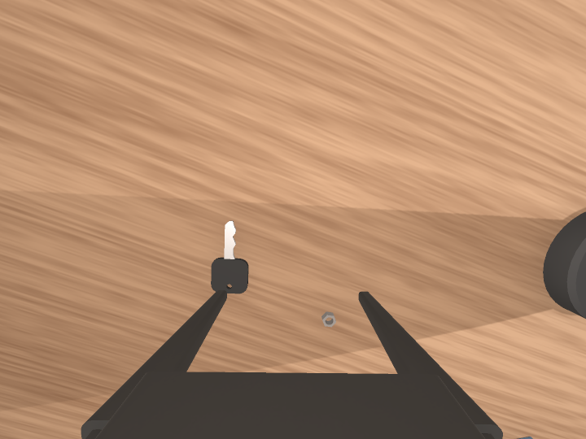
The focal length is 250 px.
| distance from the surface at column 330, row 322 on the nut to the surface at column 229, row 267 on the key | 90 mm. |
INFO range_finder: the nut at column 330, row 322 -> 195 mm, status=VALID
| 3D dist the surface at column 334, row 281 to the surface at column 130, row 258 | 153 mm. |
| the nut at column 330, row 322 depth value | 195 mm. |
